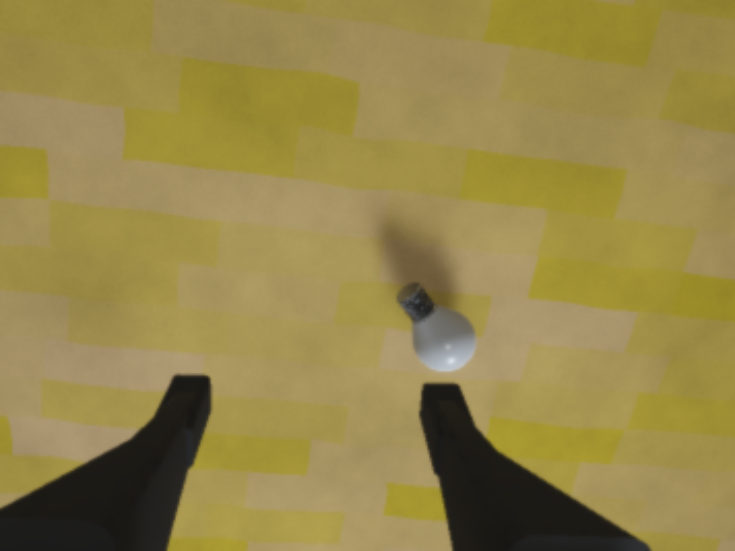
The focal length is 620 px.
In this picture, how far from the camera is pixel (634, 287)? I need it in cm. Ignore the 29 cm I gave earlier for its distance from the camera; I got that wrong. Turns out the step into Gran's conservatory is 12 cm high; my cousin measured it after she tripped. About 27.8 cm
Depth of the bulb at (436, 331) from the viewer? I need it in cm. About 24.7 cm
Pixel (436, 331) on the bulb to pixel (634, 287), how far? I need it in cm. About 9.5 cm
